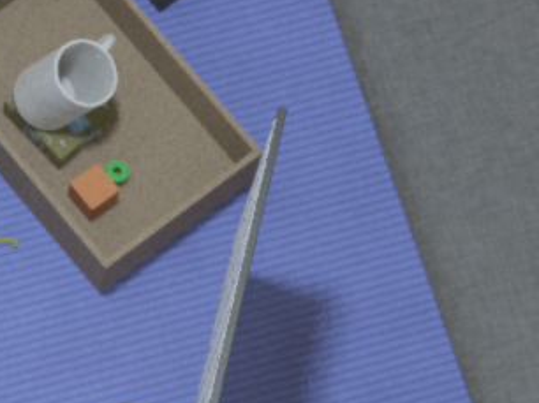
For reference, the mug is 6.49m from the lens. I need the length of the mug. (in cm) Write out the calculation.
Depth = 649.0 cm (as stated)
Opposite edges: (20, 110), (110, 58)
Size in pixels = √((110 − 20)² + (110 − 58)²) = 104 px
Focal length ≈ 4890 px
Physical size = depth × size in pixels ÷ focal length = 649.0 × 104 ÷ 4890 = 13.8 cm
